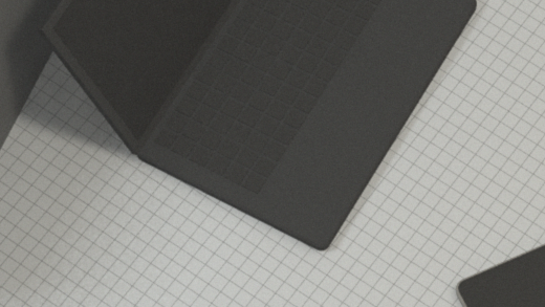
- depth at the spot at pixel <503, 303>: 2.44 metres
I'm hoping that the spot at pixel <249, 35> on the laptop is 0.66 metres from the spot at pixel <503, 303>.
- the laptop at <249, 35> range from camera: 2.57 metres
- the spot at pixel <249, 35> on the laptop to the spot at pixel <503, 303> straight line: 0.36 metres
